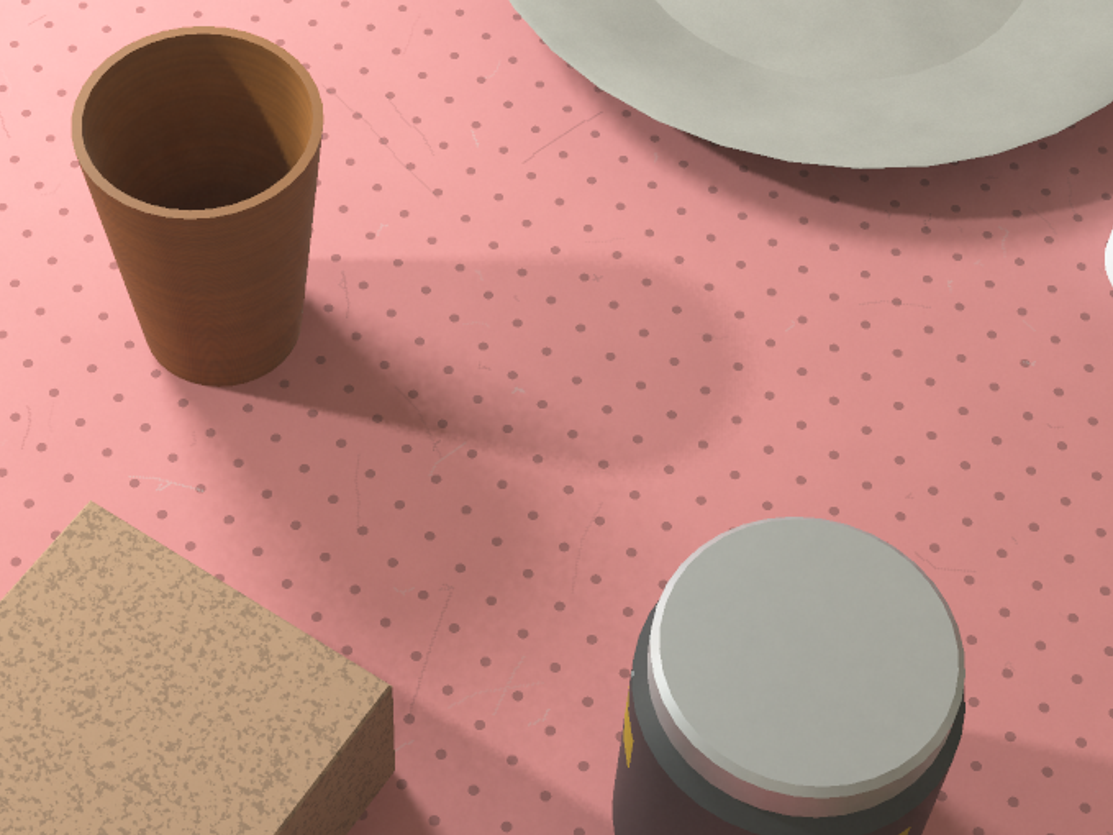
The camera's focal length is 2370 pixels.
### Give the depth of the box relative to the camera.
61 centimetres.

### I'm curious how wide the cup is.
6.7 centimetres.

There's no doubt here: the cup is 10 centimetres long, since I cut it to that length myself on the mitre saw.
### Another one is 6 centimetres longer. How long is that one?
16 centimetres.

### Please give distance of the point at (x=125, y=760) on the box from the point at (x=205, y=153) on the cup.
18.6 centimetres.

